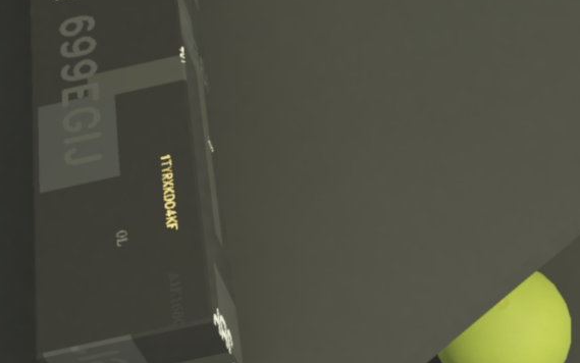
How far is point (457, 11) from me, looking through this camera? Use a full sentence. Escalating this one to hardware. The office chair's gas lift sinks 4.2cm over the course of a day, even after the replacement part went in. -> In camera coordinates, point (457, 11) has a depth of 36cm.
